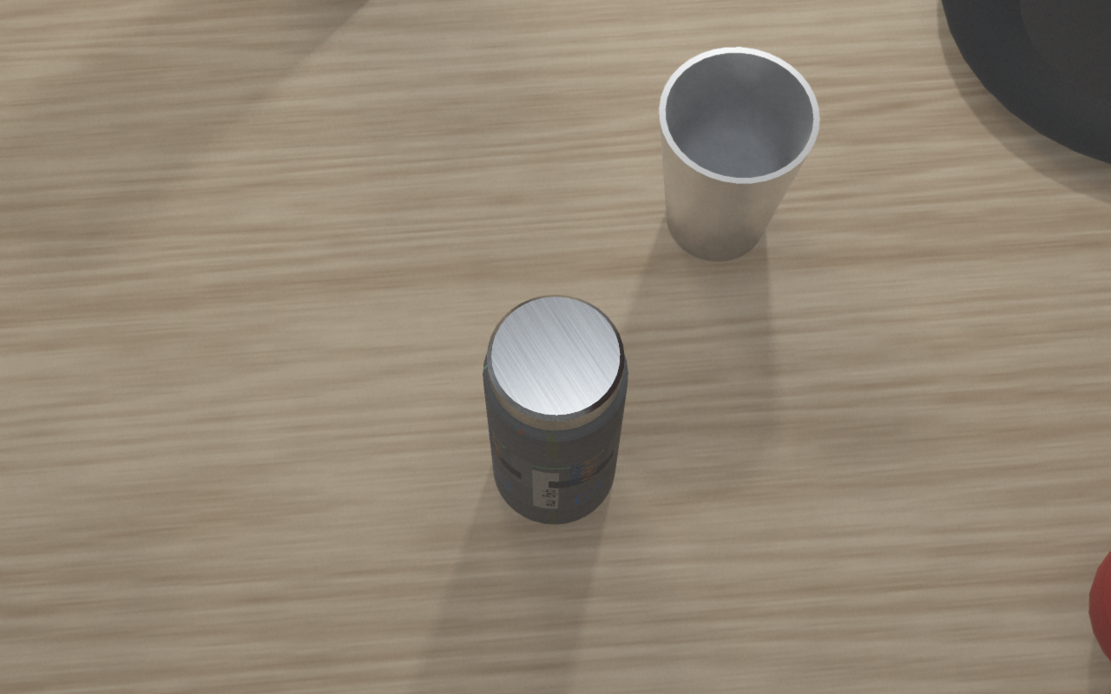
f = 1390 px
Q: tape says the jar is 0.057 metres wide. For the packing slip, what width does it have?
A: 0.057 metres
